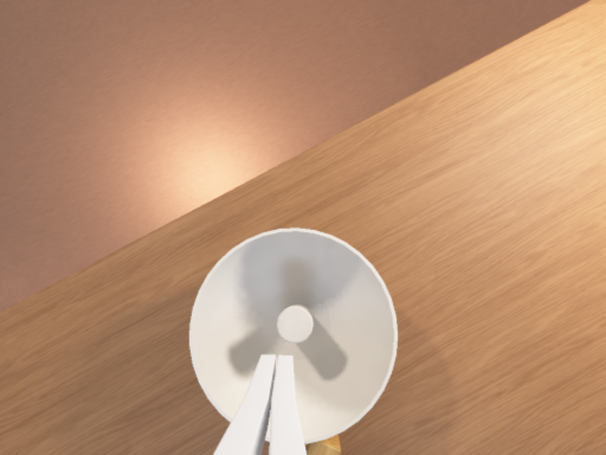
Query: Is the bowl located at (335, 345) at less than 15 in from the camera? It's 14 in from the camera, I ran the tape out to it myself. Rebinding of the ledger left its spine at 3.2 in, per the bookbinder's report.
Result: Yes.
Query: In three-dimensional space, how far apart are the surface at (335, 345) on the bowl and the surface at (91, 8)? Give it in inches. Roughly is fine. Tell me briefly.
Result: I get 53 in.
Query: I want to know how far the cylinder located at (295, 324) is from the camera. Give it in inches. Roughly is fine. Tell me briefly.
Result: The camera is 12 in from the cylinder located at (295, 324).
